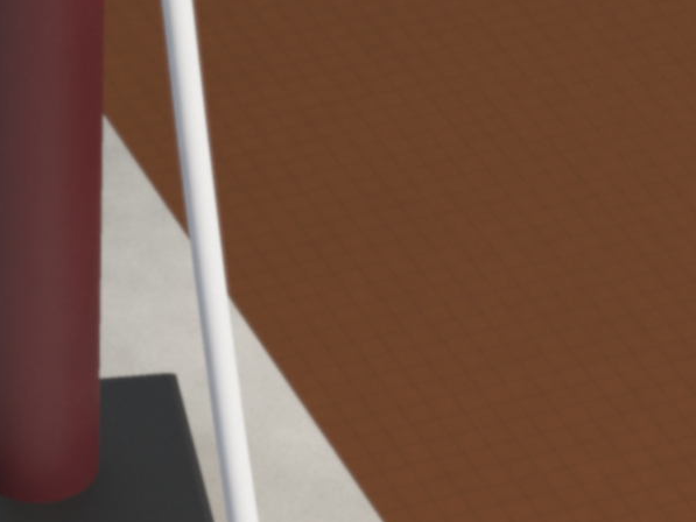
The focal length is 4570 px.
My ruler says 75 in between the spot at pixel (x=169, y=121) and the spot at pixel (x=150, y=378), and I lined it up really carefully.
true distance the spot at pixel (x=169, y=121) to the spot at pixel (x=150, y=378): 75 in
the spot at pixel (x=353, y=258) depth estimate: 117 in
